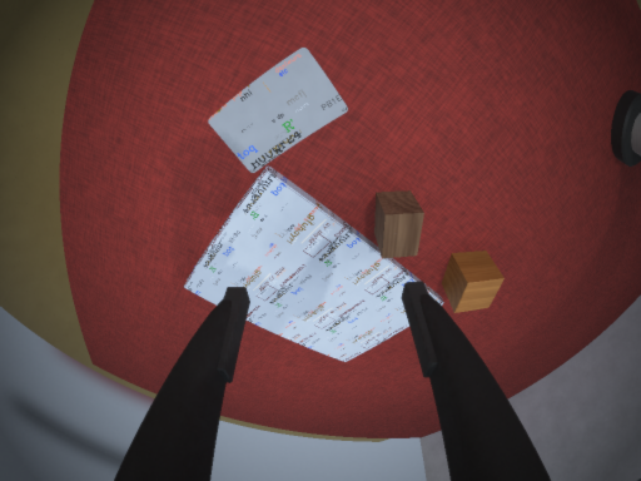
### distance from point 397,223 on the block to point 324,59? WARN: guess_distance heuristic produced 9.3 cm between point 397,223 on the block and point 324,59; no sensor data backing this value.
12.3 cm

